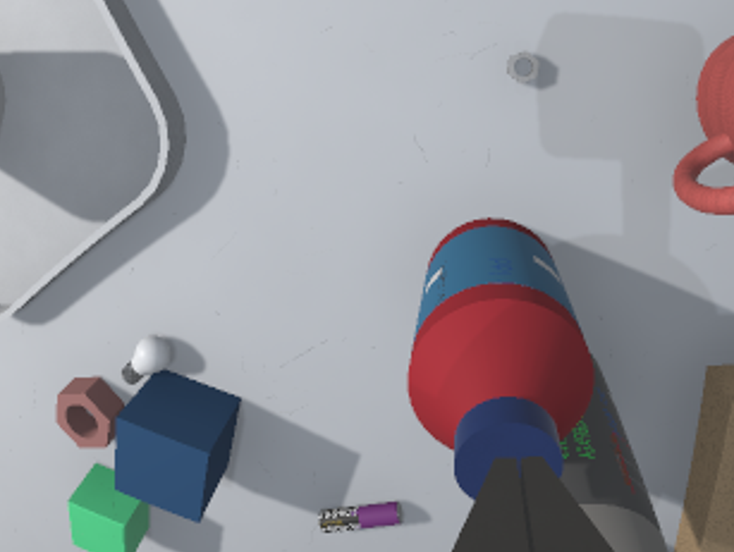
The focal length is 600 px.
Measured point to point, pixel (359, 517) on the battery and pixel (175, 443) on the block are 121mm apart.
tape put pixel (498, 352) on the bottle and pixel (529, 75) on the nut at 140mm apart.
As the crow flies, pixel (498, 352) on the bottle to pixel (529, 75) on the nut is 140mm.
